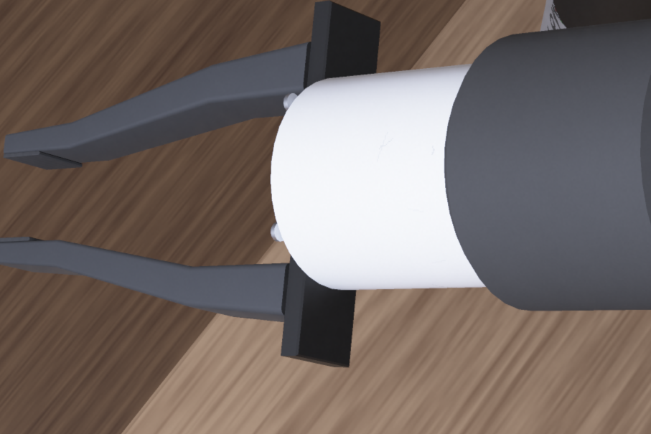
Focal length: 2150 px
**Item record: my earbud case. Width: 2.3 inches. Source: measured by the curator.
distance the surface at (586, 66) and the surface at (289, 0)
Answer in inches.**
Roughly 45.5 inches

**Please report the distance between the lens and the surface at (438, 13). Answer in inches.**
Roughly 64.1 inches

